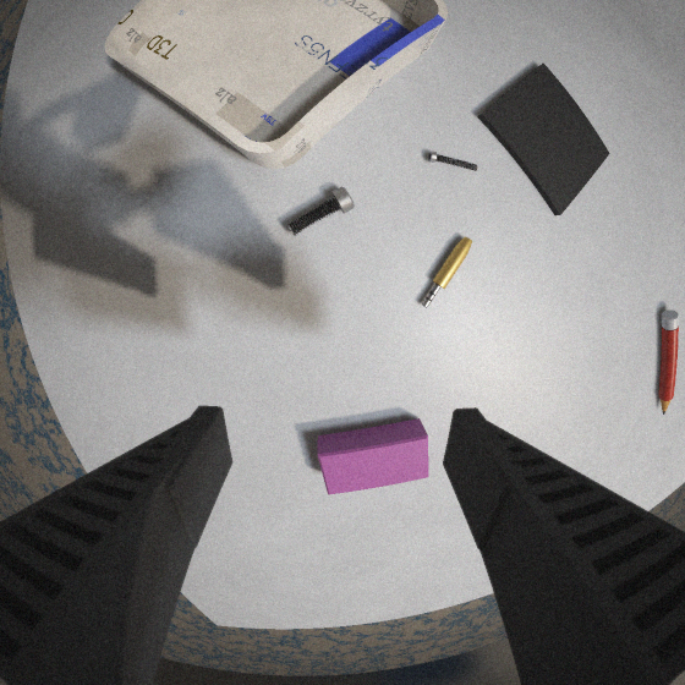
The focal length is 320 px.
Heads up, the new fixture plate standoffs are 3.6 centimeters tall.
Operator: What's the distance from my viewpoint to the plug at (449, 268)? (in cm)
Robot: 15.3 centimeters
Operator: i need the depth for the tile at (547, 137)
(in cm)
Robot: 13.2 centimeters
